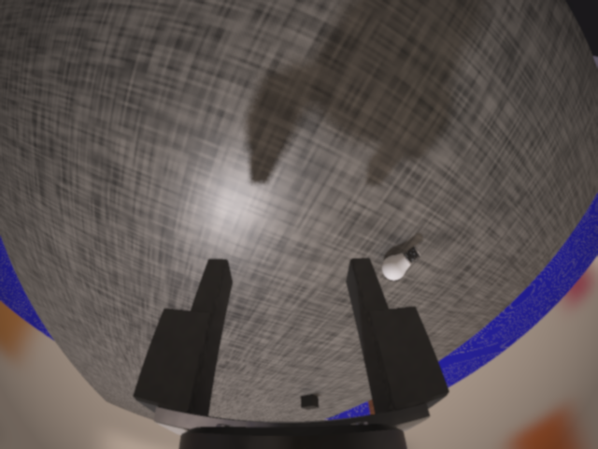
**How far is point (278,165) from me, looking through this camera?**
It's roughly 6.1 inches from the lens.

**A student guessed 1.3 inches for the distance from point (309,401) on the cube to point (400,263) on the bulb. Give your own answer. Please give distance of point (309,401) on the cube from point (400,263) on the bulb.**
I get 14.8 inches.

